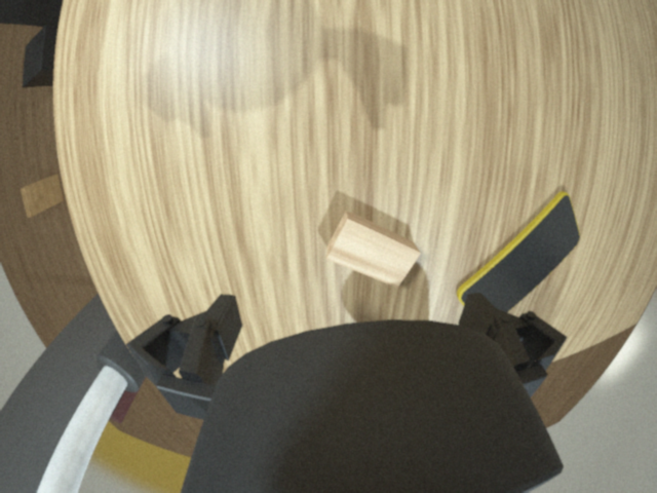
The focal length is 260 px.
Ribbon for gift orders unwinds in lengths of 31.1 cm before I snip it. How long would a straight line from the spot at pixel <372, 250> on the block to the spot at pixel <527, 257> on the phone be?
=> 15.6 cm.
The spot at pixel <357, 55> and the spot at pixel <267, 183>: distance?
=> 10.9 cm.
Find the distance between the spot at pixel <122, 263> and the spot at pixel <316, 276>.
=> 20.4 cm.
